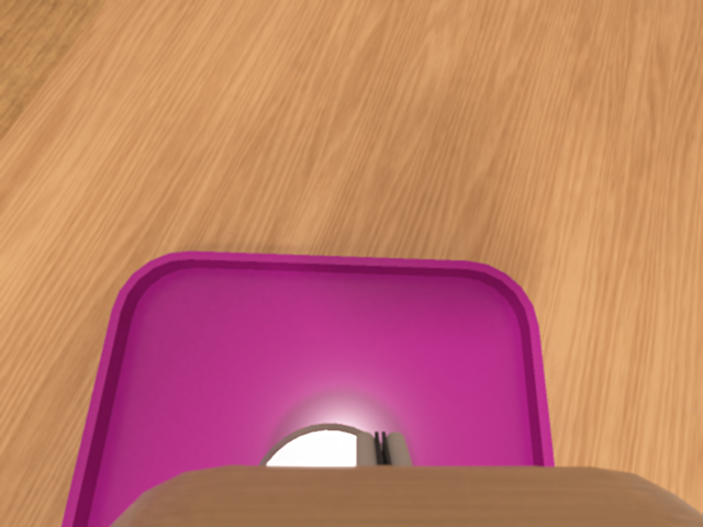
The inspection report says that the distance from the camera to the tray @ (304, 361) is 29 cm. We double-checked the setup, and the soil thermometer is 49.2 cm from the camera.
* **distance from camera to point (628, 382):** 28.9 cm
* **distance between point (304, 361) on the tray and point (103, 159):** 22 cm
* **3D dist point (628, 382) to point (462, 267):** 12.6 cm
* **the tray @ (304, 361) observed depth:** 29 cm
